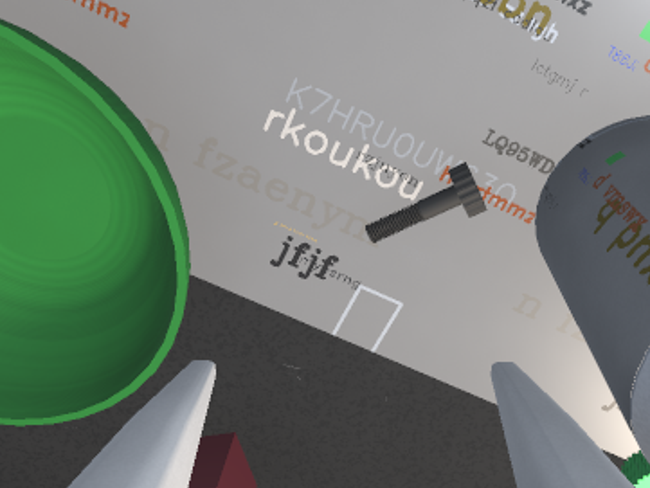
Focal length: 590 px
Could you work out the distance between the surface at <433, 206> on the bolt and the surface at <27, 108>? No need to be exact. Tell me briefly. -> My estimate is 6 inches.
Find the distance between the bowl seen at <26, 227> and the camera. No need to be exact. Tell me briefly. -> Roughly 10 inches from the viewpoint.
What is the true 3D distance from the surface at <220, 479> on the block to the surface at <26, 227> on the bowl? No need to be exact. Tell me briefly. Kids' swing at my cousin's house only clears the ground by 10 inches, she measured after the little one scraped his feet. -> Around 5 inches.
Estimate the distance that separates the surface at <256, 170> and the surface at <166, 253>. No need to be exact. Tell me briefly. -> I get 2 inches.
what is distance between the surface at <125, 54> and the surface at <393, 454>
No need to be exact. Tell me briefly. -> Roughly 8 inches.
